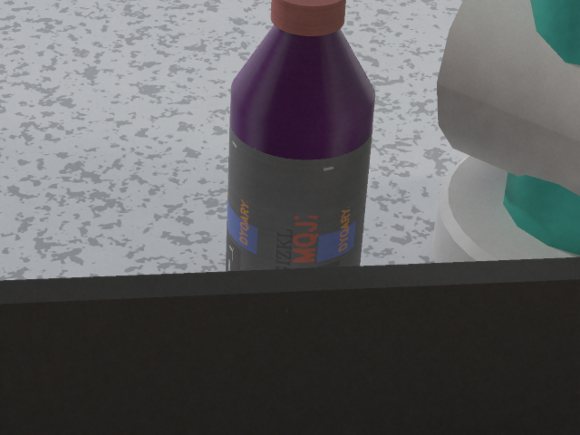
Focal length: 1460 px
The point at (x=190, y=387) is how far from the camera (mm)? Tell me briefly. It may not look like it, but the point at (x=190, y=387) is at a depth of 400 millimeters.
The range from the camera to the point at (x=190, y=387) is 400 millimeters.
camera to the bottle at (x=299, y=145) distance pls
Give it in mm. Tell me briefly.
The distance between the lens and the bottle at (x=299, y=145) is 589 millimeters.
